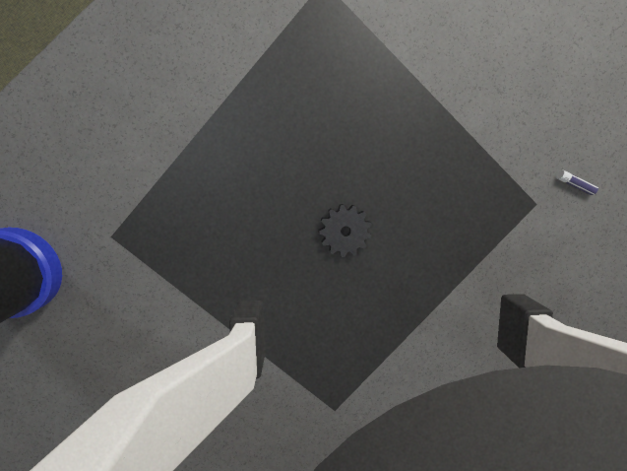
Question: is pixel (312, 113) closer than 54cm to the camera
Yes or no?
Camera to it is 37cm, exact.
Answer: yes

